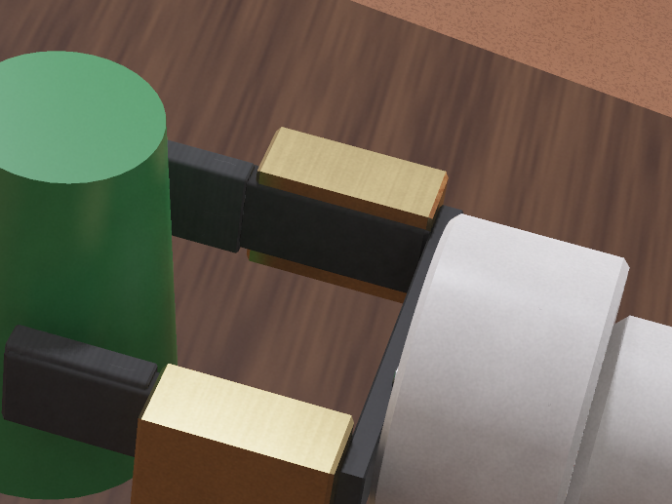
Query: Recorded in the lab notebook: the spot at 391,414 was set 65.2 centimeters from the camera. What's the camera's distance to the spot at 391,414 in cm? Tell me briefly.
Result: 65.2 cm.
